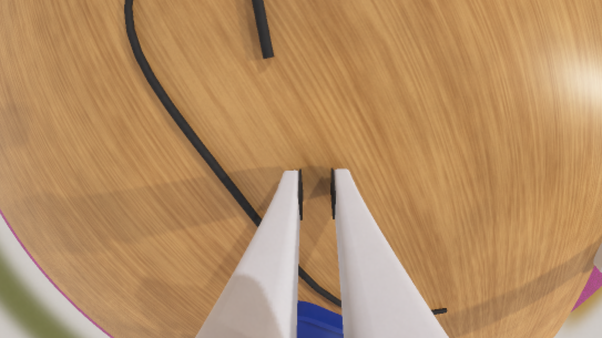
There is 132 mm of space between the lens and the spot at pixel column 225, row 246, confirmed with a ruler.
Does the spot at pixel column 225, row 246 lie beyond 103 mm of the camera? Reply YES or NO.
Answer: YES.
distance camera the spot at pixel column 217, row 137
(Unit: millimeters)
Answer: 104
